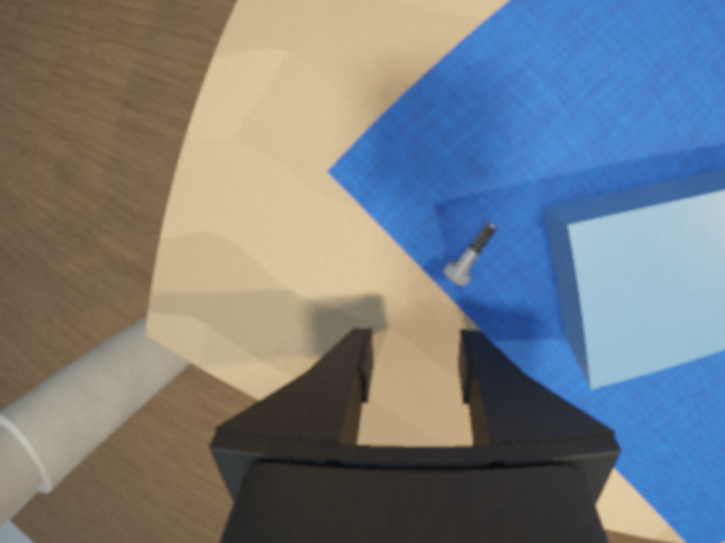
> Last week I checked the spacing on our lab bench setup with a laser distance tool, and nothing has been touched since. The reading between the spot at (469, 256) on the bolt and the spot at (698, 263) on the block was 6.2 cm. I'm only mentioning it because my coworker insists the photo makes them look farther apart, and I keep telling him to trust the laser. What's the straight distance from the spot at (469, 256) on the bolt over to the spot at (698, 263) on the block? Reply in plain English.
Straight line: 6.2 cm.
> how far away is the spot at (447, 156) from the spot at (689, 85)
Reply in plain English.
Straight line: 8 cm.
